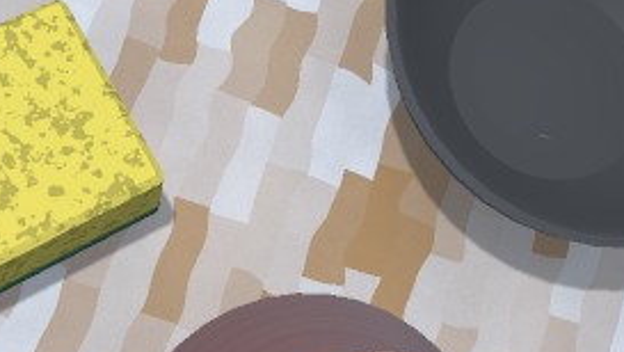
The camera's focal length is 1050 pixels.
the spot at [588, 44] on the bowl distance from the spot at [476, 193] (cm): 8.9
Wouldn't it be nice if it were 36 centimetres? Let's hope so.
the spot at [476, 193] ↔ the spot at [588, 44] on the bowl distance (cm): 8.9
